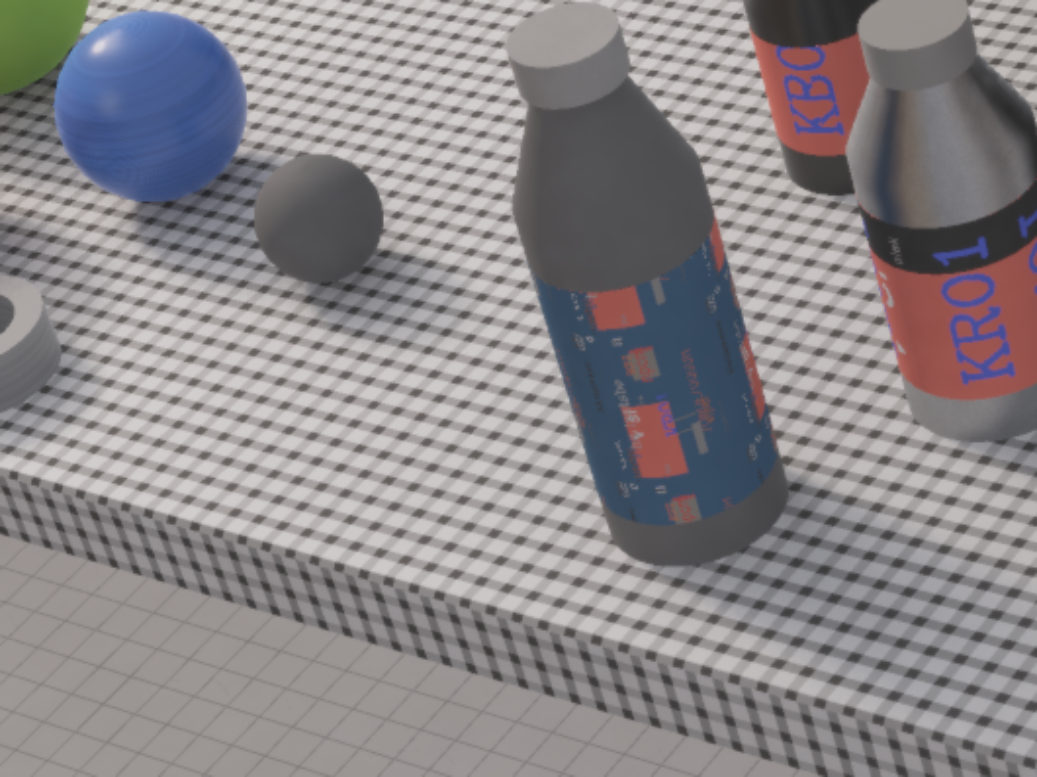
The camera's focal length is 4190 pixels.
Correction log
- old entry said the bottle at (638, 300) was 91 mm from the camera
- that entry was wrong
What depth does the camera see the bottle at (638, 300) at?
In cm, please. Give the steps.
True size ≈ 5.1 cm
Edge pixels: (542, 309), (726, 257)
Size in pixels = √((726 − 542)² + (309 − 257)²) = 191 px
Depth = focal length × true size / size in pixels = 4190 × 5.1 / 191 = 111.9 cm
